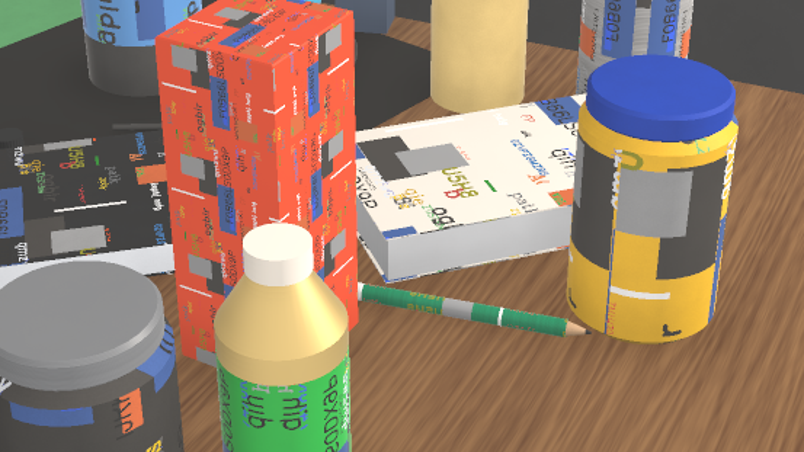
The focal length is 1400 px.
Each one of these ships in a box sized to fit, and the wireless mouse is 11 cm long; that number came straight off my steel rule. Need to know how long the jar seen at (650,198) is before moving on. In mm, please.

153mm

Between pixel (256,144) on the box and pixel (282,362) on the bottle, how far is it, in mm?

112mm

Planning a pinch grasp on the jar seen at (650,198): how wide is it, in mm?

79mm

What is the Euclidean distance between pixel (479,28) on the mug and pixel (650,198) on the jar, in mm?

282mm

